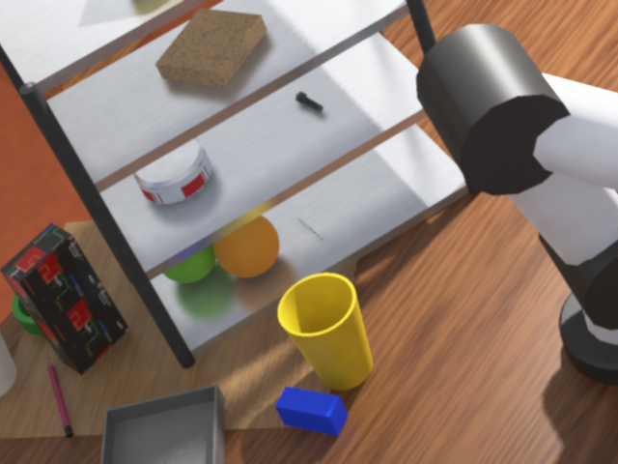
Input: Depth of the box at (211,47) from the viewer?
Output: approx. 1.5 metres
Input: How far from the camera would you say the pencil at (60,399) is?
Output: approx. 1.7 metres
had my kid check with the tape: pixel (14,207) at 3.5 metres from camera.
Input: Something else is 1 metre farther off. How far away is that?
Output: 4.5 metres
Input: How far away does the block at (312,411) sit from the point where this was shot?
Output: approx. 1.5 metres
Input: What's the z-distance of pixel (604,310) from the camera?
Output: approx. 1.4 metres
